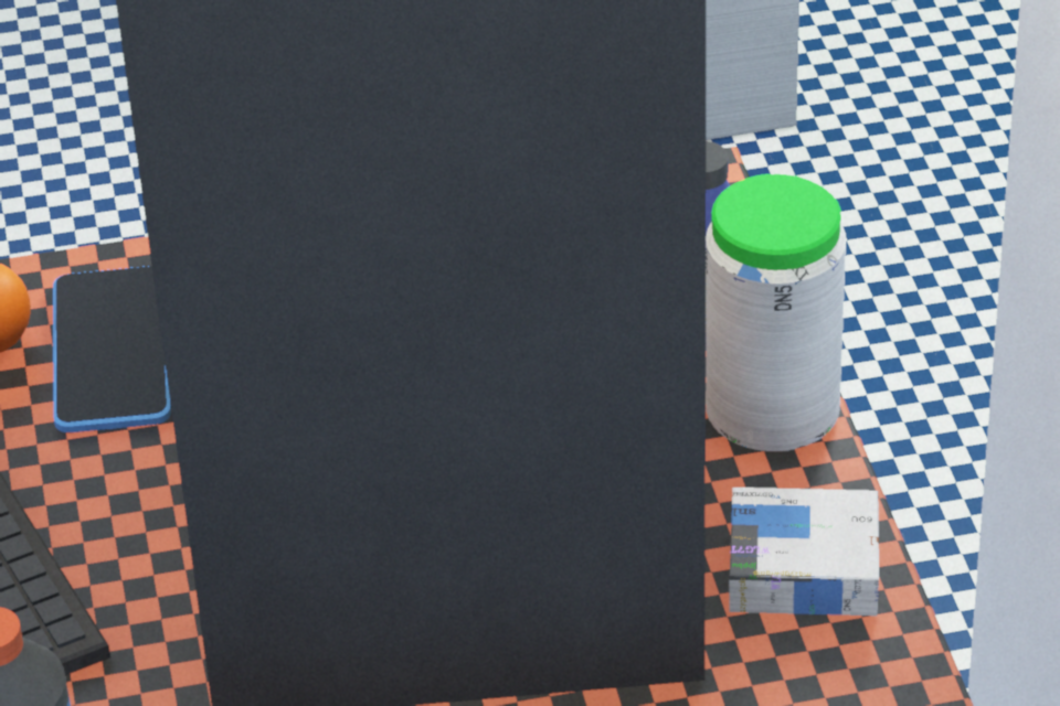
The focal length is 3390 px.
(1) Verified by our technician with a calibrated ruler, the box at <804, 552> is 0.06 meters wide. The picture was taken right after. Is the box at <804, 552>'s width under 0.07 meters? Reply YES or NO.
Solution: YES
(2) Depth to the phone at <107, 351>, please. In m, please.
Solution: 1.52
